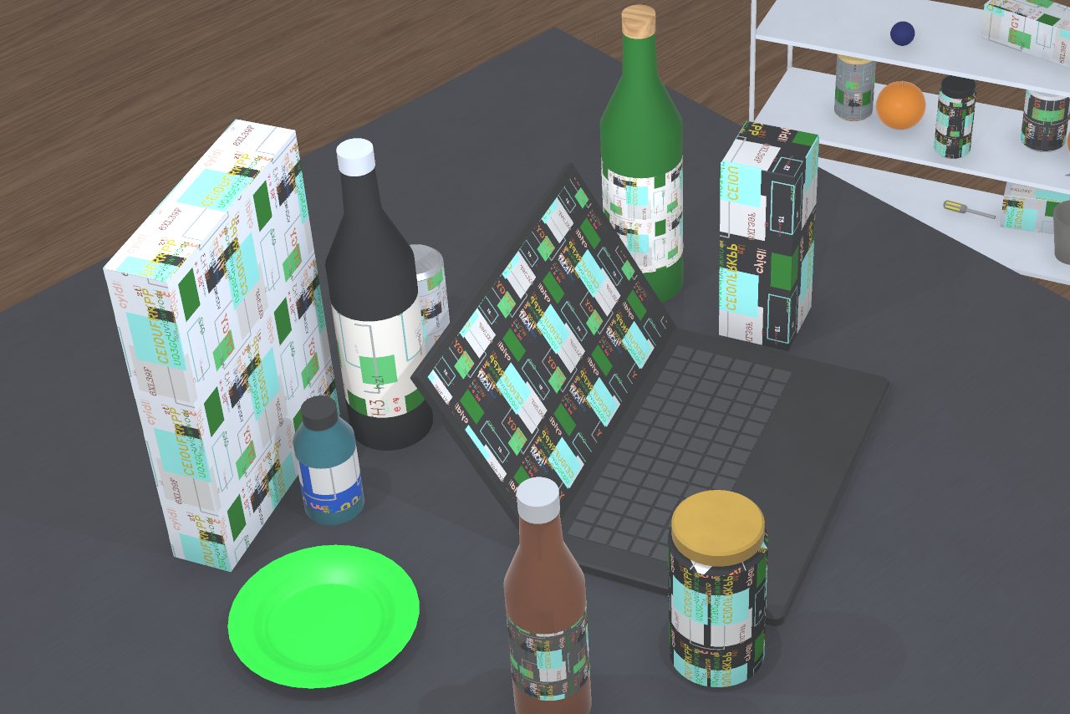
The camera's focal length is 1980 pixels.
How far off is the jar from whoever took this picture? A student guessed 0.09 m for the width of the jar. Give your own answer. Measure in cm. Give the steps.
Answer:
Actual span ~ 7.3 cm
Edges: (669, 588), (766, 588)
Span in pixels = 766 - 669 = 97 px
Depth = focal length * actual span / span in pixels = 1980 * 7.3 / 97 = 149.0 cm
